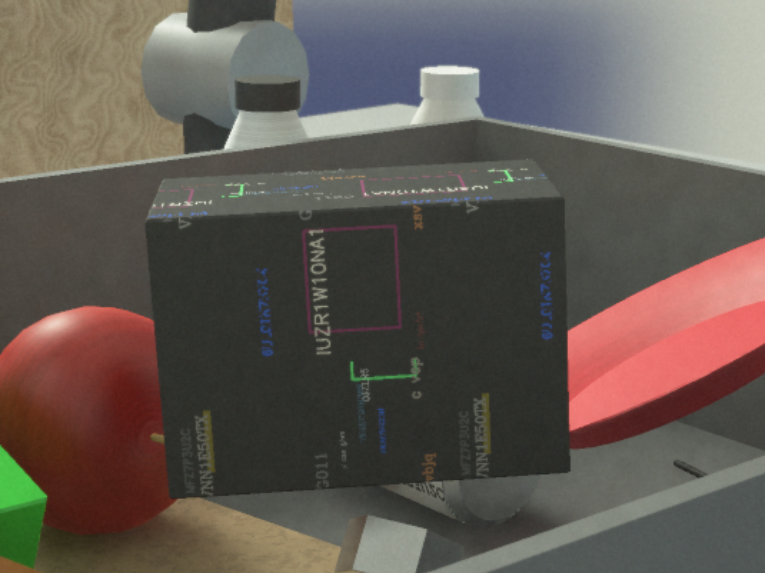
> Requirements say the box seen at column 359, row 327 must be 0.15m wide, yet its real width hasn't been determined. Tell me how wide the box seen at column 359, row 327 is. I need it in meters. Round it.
Around 0.11m.
